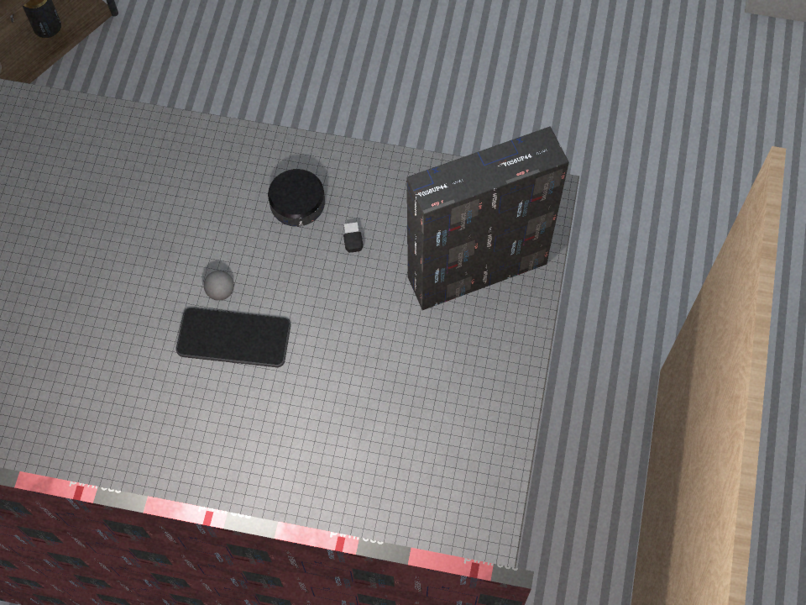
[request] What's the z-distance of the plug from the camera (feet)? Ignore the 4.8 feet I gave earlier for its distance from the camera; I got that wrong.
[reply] Estimated at 6.3 feet.
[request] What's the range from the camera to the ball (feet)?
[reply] Estimated at 6.1 feet.
